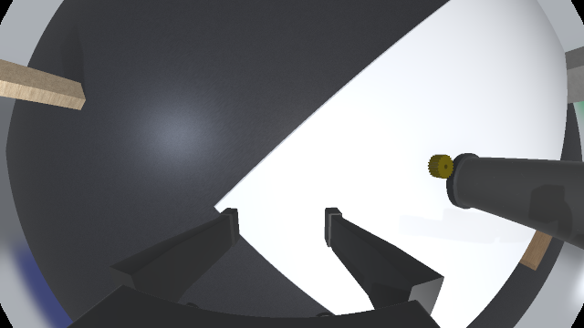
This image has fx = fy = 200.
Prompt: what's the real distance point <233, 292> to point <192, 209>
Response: Somewhere around 50.4 cm.

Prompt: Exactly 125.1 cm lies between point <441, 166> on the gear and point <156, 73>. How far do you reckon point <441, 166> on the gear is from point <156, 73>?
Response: 125.1 cm, as you mentioned.

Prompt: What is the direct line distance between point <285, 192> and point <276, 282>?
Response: 86.9 cm

